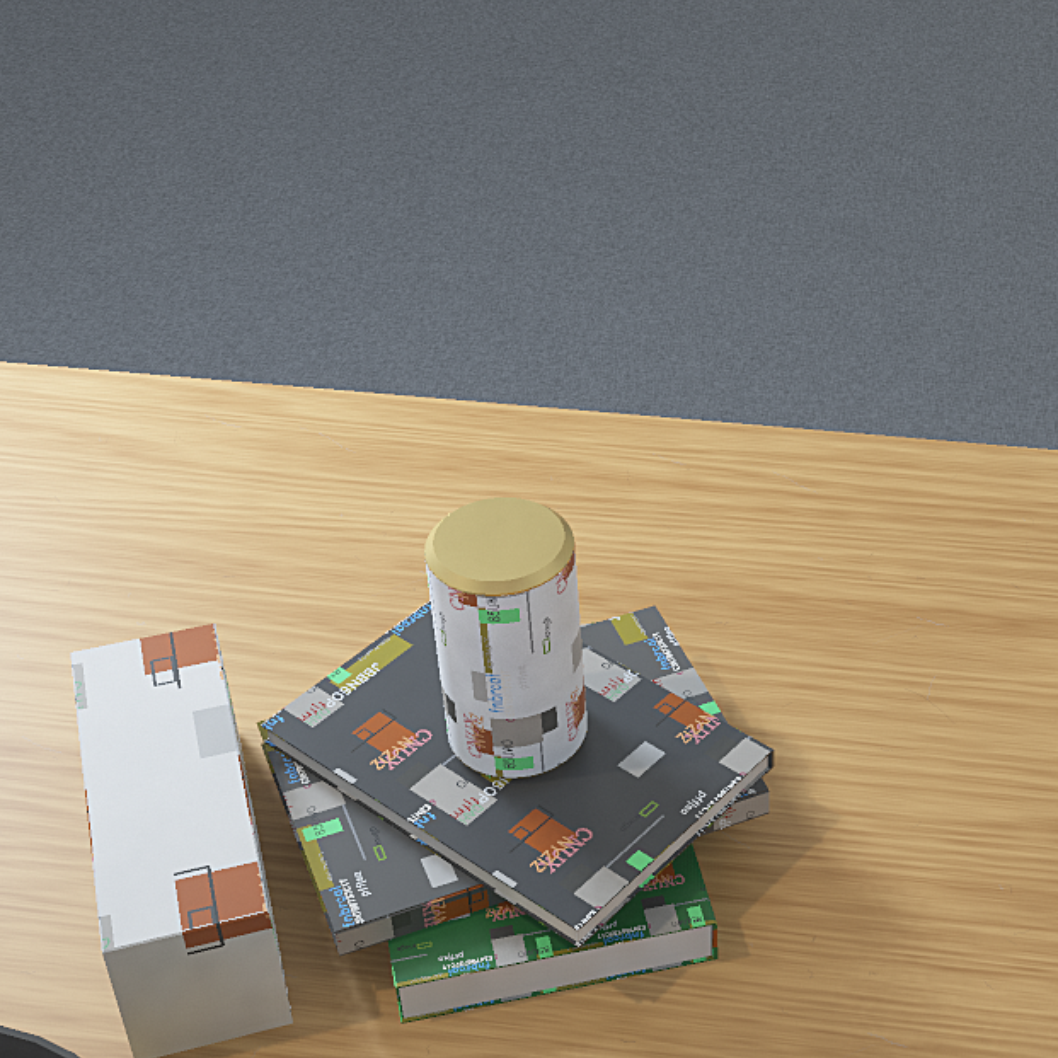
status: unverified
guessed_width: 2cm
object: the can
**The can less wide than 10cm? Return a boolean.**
true

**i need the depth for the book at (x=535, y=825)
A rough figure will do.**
97cm

